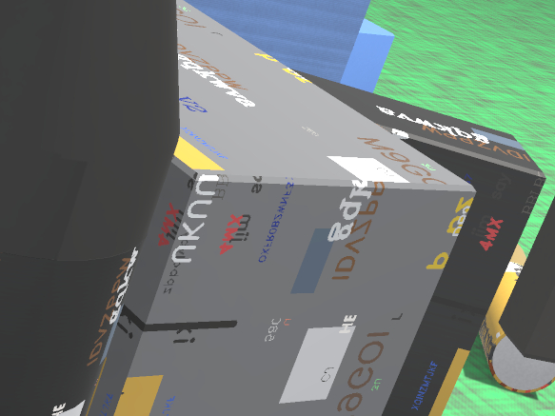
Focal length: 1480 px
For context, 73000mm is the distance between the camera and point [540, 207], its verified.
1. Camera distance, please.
That 73000mm doesn't fit this picture. I'd estimate 601mm.
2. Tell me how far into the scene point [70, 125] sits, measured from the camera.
~174mm
